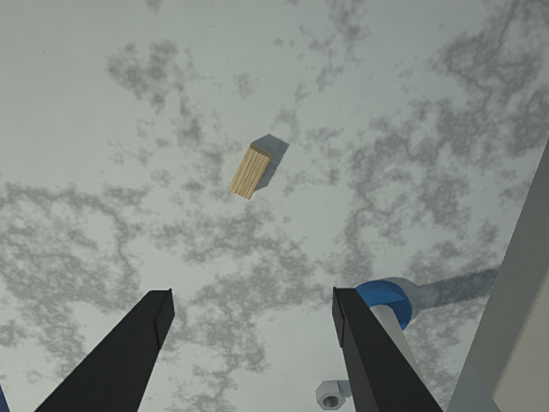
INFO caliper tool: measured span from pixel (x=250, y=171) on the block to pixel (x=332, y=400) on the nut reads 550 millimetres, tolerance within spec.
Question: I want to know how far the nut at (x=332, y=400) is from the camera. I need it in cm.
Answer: 76.7 cm

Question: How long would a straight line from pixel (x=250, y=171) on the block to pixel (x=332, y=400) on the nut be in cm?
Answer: 55 cm

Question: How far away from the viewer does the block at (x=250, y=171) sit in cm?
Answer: 53.8 cm

